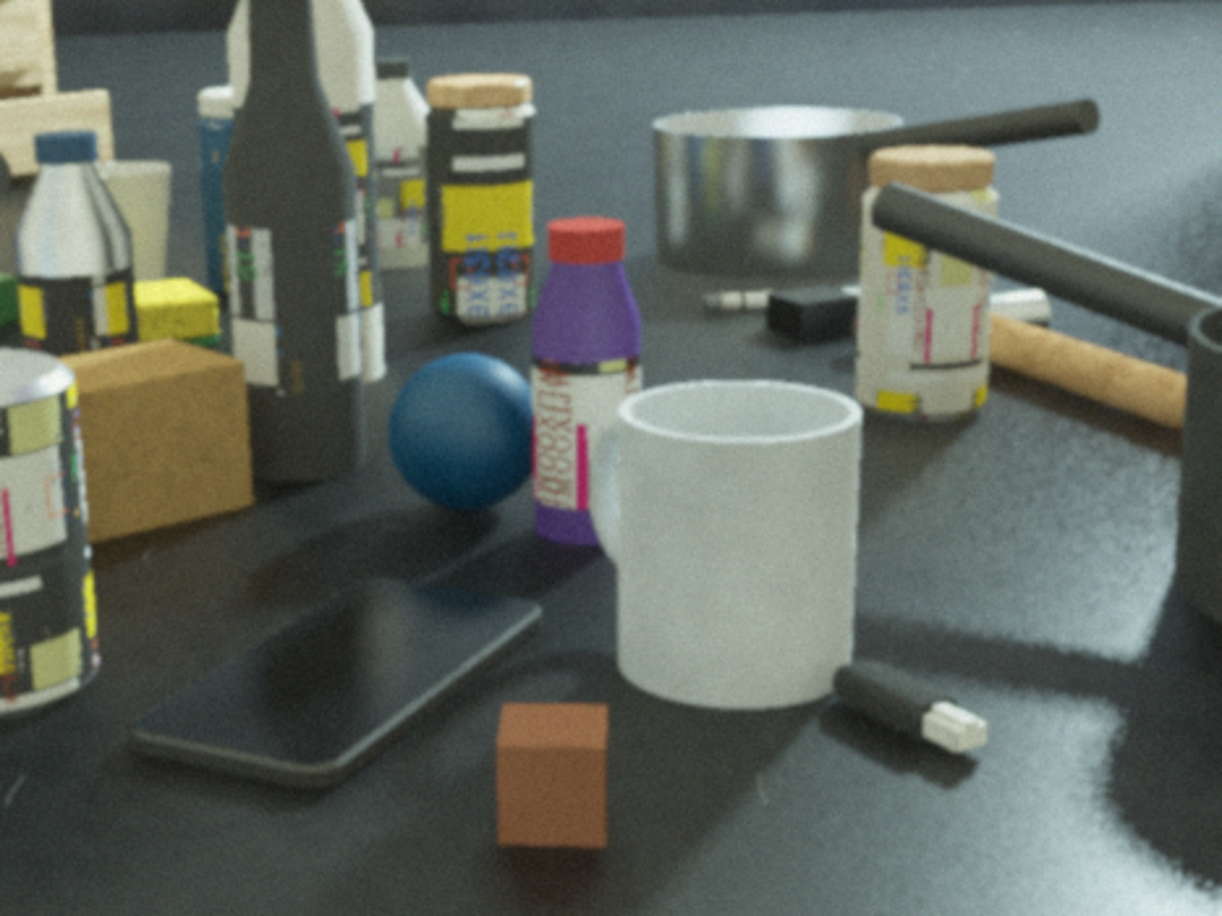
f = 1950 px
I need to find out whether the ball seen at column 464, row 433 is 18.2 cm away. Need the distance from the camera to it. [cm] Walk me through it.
Physical size ~ 6.0 cm
Endpoints: (388, 431), (532, 431)
Apparent size = 532 - 388 = 144 px
Distance = focal length * physical size / apparent size = 1950 * 6.0 / 144 = 81.2 cm
